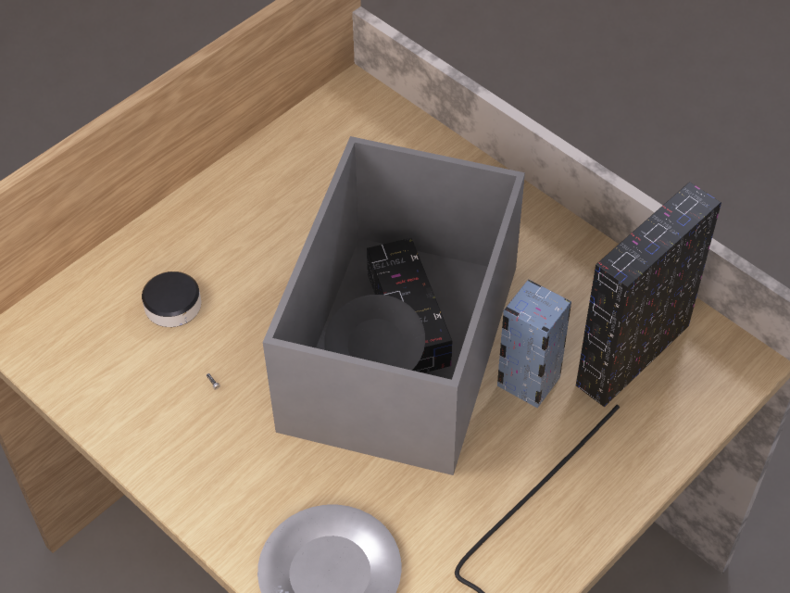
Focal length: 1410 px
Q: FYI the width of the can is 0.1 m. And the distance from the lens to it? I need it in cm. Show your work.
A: True span ≈ 10.0 cm (as stated)
Opposite edges: (142, 299), (200, 299)
Span in pixels = 200 - 142 = 58 px
Distance = focal length × true span / span in pixels = 1410 × 10.0 / 58 = 243.1 cm
